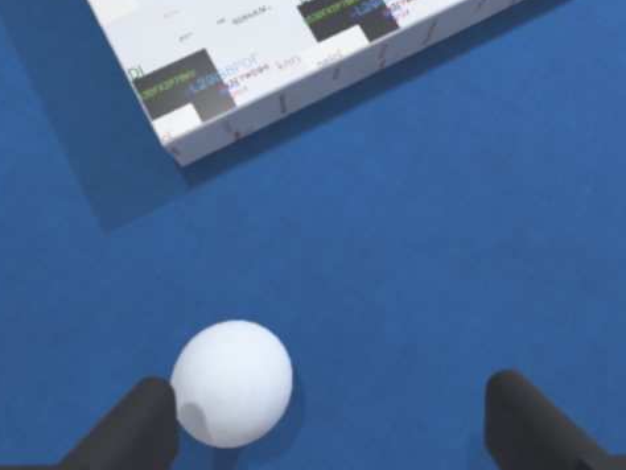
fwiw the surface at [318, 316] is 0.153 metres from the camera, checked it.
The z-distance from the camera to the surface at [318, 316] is 0.153 metres.
